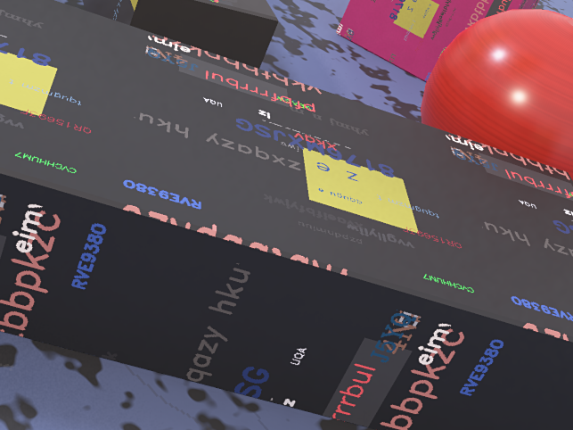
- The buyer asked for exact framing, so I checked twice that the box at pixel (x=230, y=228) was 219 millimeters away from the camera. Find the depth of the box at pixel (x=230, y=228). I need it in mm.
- 219 millimeters
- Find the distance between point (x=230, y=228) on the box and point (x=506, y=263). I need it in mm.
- about 78 millimeters
